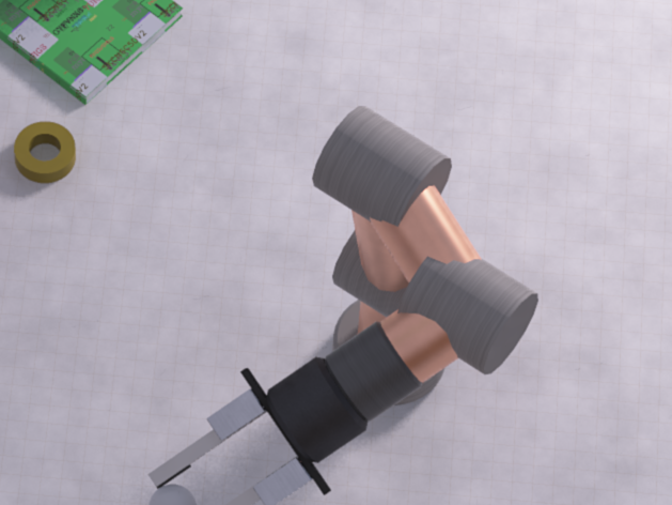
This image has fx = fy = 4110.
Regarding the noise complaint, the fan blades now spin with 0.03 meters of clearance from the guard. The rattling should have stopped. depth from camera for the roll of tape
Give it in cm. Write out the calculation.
Physical size ~ 6.0 cm
Endpoints: (14, 152), (75, 152)
Size in pixels = 75 - 14 = 61 px
Distance = focal length * physical size / size in pixels = 4110 * 6.0 / 61 = 404.3 cm
